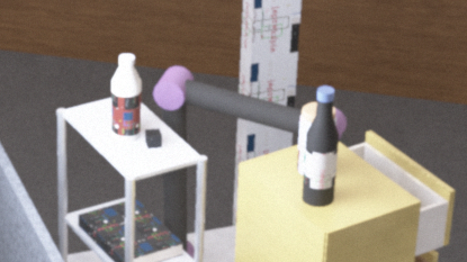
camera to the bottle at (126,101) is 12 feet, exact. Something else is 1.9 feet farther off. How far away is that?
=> 13.9 feet
